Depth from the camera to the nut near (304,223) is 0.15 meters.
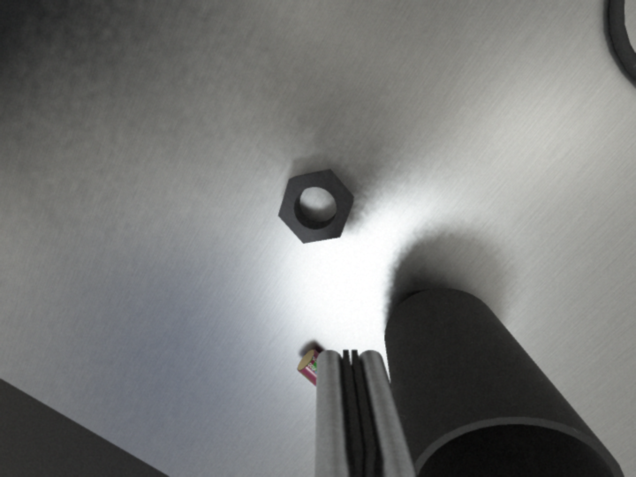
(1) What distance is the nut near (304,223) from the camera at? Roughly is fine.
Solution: 0.15 meters.
